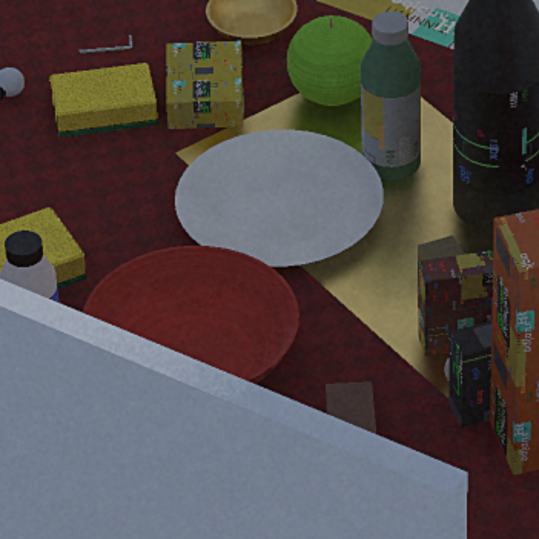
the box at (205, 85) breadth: 0.07 m
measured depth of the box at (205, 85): 2.82 m
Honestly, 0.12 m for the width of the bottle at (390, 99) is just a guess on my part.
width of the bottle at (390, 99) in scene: 0.05 m
